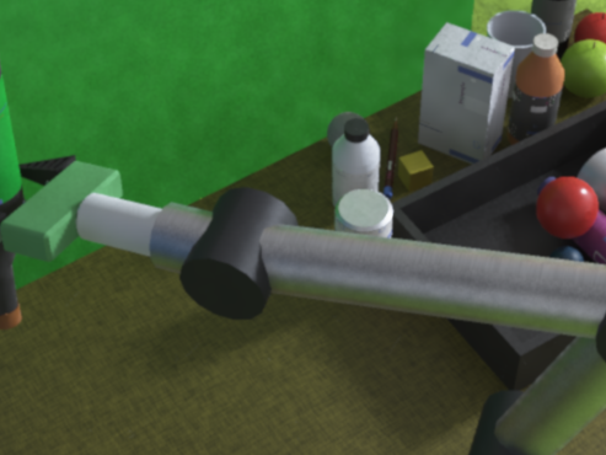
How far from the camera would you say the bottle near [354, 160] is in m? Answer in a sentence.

The z-distance from the camera to the bottle near [354, 160] is 1.5 m.

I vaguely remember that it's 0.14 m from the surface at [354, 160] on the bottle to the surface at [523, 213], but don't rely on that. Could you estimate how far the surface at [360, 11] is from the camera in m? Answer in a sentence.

The distance between the lens and the surface at [360, 11] is 1.95 m.

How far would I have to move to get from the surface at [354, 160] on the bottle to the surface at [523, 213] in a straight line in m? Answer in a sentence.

The vector from the surface at [354, 160] on the bottle to the surface at [523, 213] has a length of 0.24 m.

